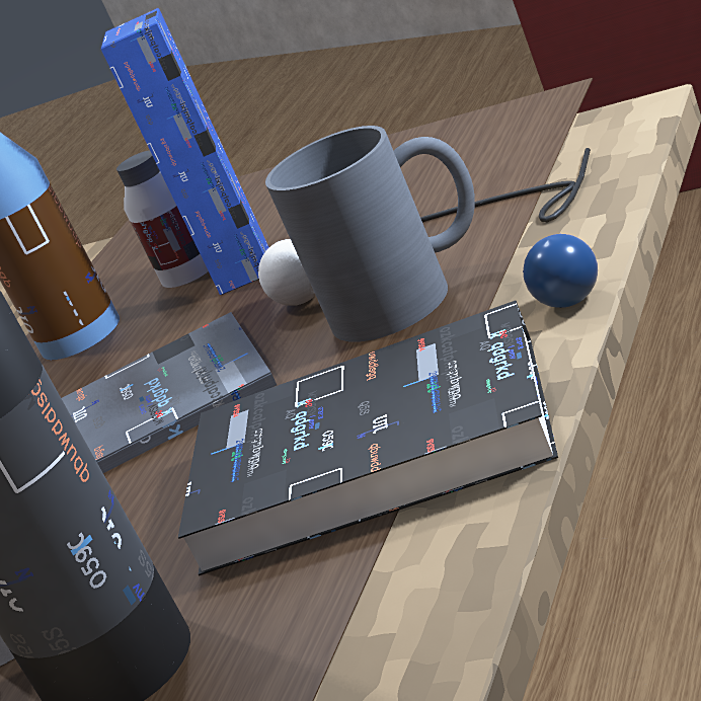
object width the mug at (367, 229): 4.4 inches.
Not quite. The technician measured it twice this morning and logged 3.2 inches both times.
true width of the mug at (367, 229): 3.2 inches.
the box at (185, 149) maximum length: 5.5 inches.
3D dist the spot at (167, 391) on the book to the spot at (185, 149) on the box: 5.2 inches.
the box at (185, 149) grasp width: 1.3 inches.
